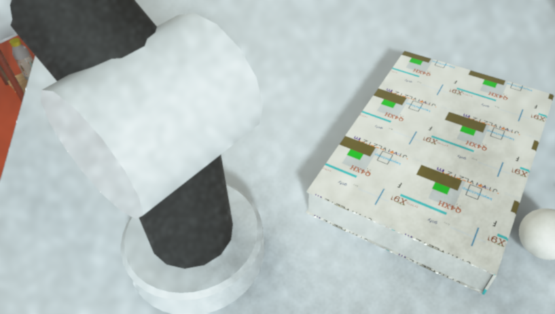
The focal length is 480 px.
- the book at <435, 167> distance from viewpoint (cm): 44
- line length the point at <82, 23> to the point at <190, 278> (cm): 20
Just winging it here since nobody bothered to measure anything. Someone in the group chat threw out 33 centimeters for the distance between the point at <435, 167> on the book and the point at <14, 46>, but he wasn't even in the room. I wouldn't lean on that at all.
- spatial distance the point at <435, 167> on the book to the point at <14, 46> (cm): 149
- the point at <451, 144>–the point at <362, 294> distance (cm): 17
